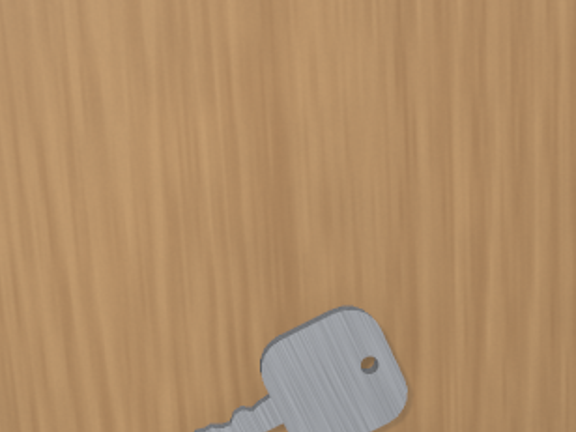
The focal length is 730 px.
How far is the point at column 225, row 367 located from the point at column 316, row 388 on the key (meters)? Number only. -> 0.02
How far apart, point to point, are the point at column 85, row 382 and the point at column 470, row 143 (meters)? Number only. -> 0.097
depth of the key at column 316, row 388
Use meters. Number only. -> 0.157
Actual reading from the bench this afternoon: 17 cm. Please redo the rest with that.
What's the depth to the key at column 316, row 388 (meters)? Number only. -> 0.17
